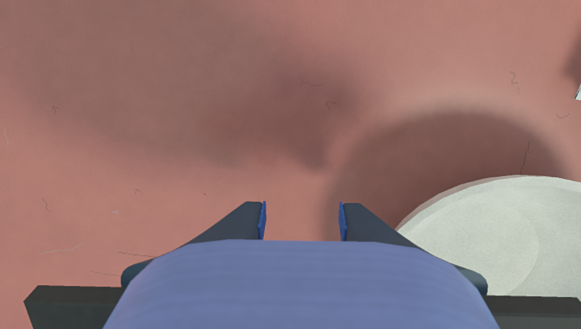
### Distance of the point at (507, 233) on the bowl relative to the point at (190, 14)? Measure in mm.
147

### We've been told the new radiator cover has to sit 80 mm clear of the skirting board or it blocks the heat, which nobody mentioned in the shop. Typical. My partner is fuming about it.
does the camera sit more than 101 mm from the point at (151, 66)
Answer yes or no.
Yes

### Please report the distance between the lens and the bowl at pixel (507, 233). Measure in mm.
158

